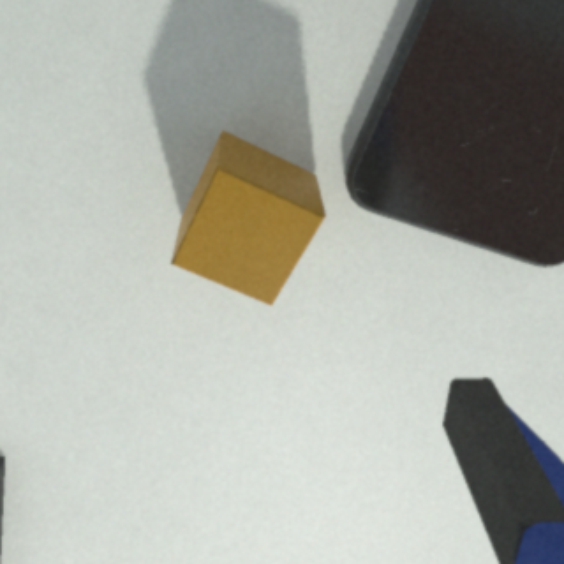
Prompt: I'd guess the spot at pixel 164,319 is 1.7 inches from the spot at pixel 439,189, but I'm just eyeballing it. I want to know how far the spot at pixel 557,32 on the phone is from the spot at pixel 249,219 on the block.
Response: 3.5 inches

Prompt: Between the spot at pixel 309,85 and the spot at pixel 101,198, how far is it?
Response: 2.7 inches

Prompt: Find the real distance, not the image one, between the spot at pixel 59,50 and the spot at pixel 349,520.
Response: 8.4 inches

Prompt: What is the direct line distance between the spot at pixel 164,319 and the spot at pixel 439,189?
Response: 3.8 inches

